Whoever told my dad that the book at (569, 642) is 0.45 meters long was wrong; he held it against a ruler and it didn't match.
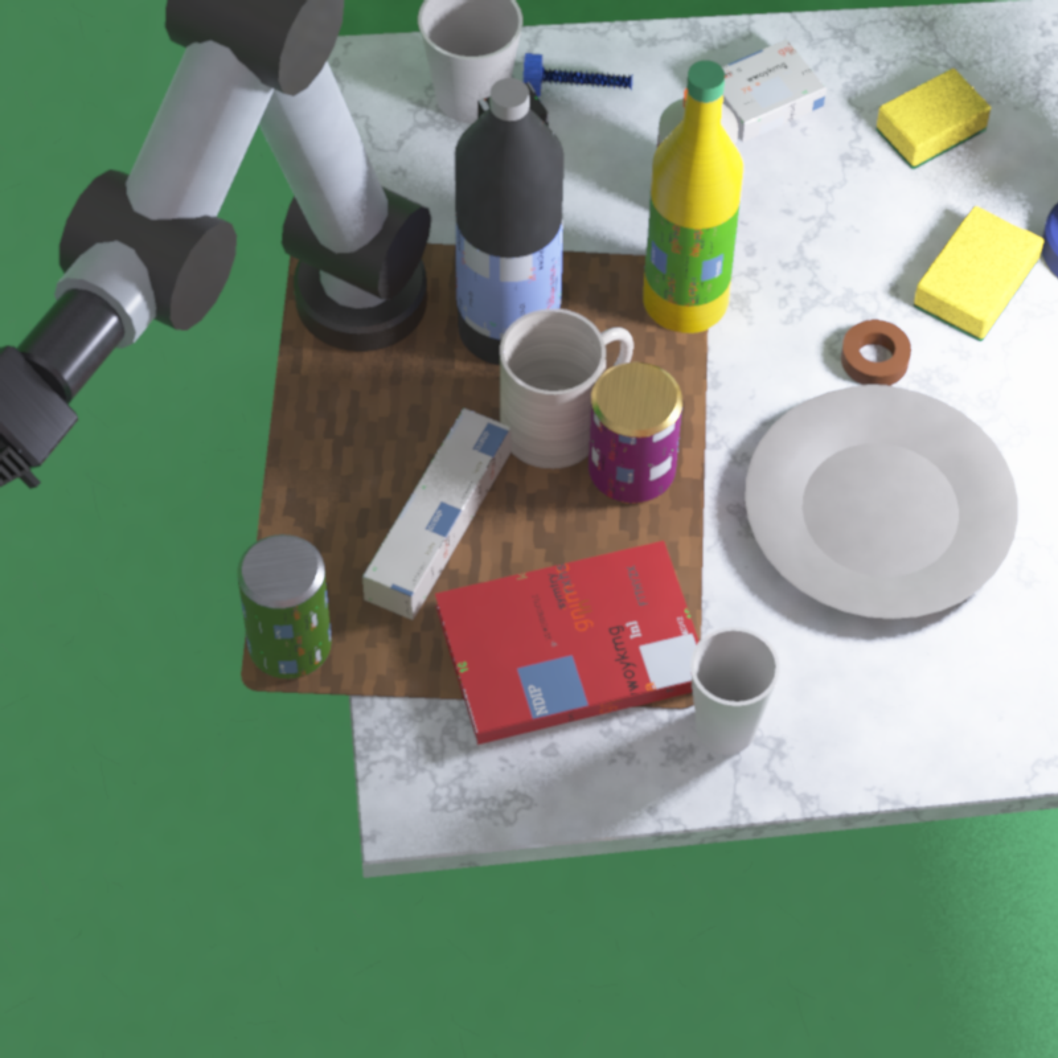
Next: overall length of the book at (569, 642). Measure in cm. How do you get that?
Depth ≈ 235.4 cm
Edge pixels: (455, 669), (687, 612)
Size in pixels = sqrt((687 - 455)^2 + (669 - 612)^2) = 239 px
Focal length ≈ 2910 px
Real size = depth * size in pixels / focal length = 235.4 * 239 / 2910 = 19.3 cm
